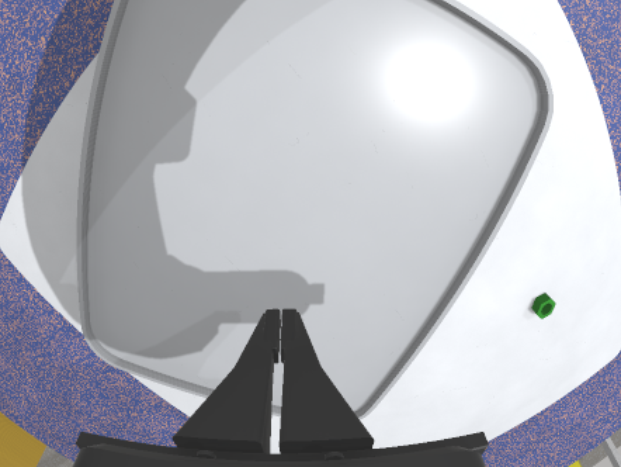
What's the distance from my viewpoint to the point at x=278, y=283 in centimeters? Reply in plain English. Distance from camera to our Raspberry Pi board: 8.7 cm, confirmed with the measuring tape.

It's 18.3 cm away.

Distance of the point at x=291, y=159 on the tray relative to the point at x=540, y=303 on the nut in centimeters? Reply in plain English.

My estimate is 19.3 cm.

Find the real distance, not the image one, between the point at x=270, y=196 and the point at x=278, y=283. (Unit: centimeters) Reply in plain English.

About 5.1 cm.

